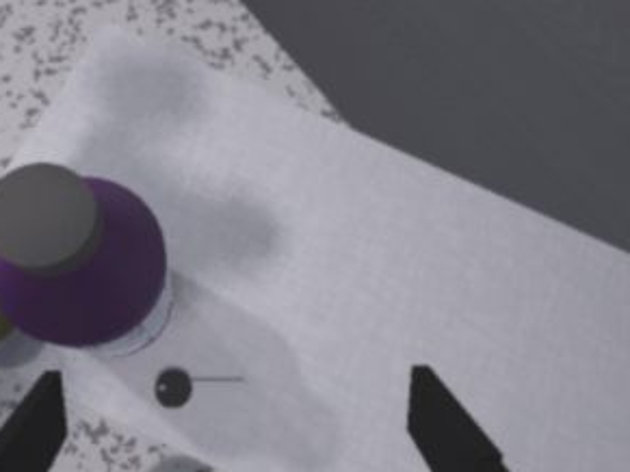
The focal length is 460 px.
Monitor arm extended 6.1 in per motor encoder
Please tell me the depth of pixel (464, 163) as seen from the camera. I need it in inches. 29.4 in.
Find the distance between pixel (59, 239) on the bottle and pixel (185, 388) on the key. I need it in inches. 6.4 in.
